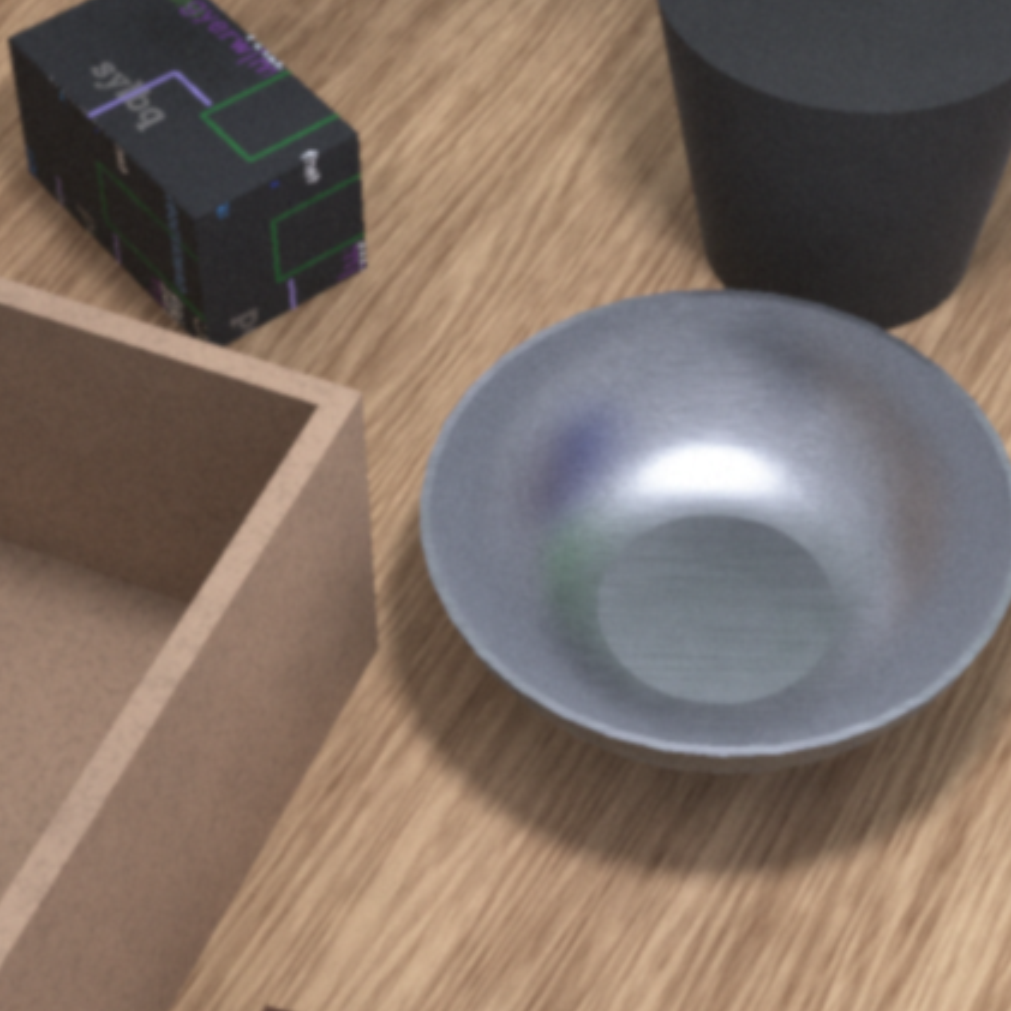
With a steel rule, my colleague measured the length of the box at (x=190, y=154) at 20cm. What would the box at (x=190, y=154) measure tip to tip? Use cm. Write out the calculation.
Physical size ≈ 20.0 cm (as stated)
Answer: 20.0 cm
